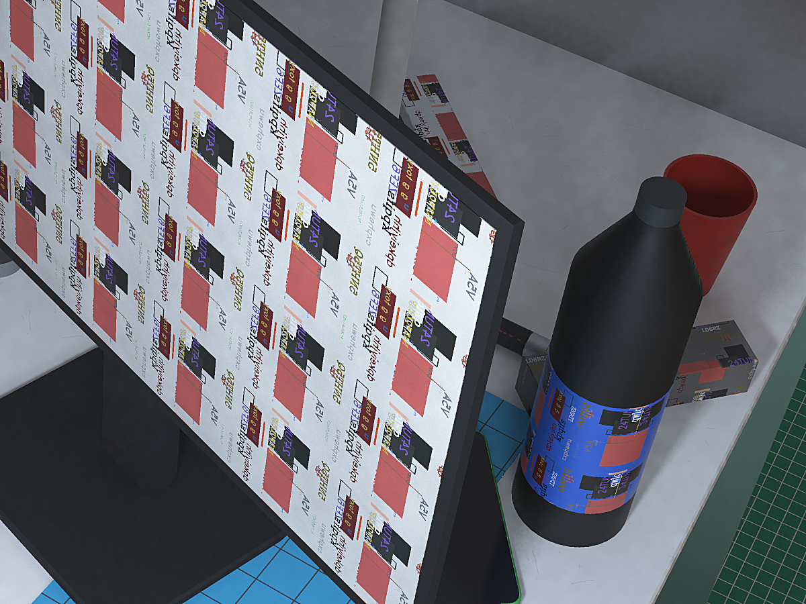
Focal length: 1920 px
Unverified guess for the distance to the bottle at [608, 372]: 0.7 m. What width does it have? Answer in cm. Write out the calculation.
Distance from the camera: about 128.4 cm
Edges: (551, 340), (674, 381)
Apparent size = sqrt((674 - 551)^2 + (381 - 340)^2) = 130 px
Actual size = distance from the camera * apparent size / focal length = 128.4 * 130 / 1920 = 8.7 cm
